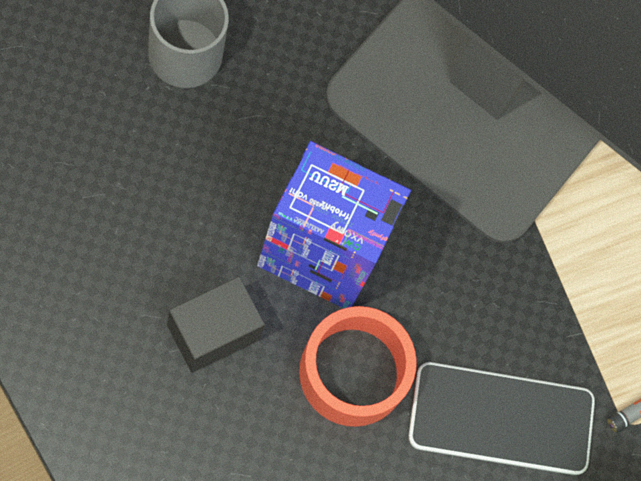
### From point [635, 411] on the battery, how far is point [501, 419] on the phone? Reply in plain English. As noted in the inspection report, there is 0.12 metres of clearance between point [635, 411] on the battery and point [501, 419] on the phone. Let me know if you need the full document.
Straight-line distance, point [635, 411] on the battery to point [501, 419] on the phone: 0.12 metres.

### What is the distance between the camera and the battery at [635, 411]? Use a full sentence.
The range from the camera to the battery at [635, 411] is 1.52 metres.

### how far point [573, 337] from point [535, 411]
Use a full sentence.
Point [573, 337] and point [535, 411] are 0.08 metres apart.

